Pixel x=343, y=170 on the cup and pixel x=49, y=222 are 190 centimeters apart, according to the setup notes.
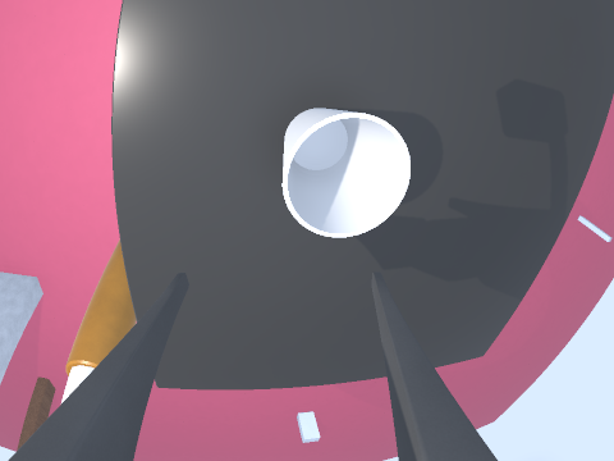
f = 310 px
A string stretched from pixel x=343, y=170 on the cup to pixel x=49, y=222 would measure 190 centimeters.
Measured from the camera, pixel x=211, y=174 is 34 centimeters away.
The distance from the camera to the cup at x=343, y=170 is 34 centimeters.
